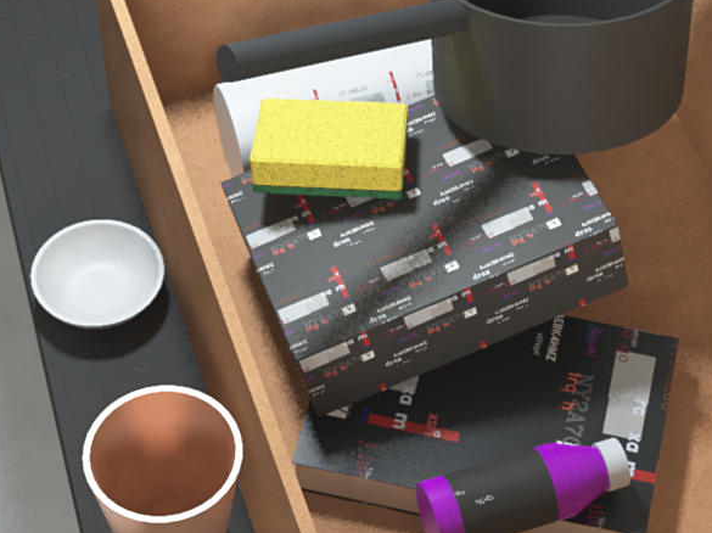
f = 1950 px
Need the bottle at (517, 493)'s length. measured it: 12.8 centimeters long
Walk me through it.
Real size: about 12.8 cm (your figure)
No estimate is needed, so the answer is 12.8 cm.
